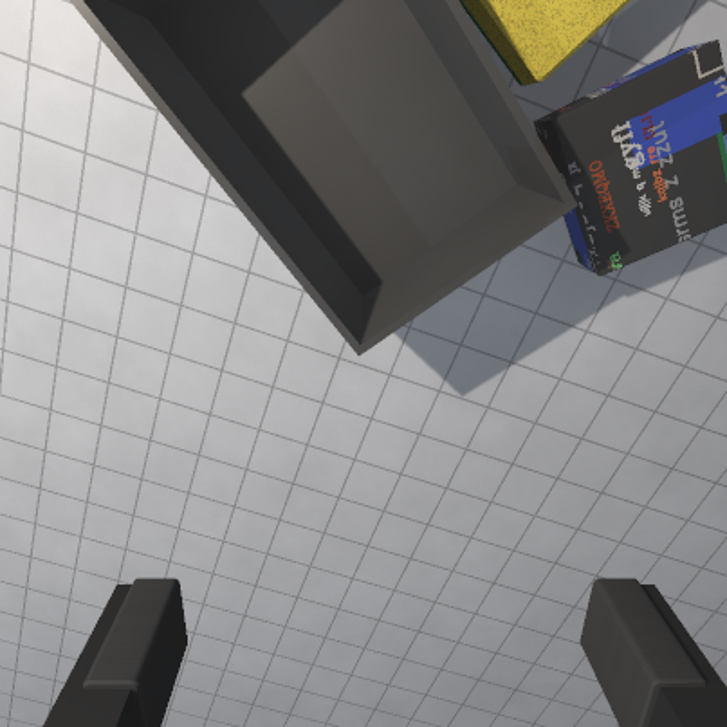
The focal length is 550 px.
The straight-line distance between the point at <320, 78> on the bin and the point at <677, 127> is 18 centimetres.
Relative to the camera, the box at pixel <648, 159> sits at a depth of 28 centimetres.
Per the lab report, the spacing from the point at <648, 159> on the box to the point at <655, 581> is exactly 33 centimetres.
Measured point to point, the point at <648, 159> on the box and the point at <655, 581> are 33 centimetres apart.
